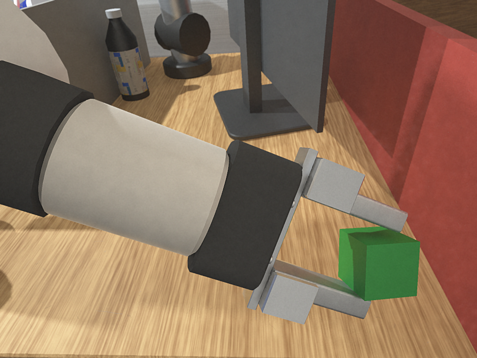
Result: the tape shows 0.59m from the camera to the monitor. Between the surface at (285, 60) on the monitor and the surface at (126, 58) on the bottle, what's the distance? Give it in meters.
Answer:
I get 0.52m.
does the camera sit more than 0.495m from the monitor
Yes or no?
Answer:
yes
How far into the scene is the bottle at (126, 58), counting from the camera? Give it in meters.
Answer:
The camera is 0.897m from the bottle at (126, 58).
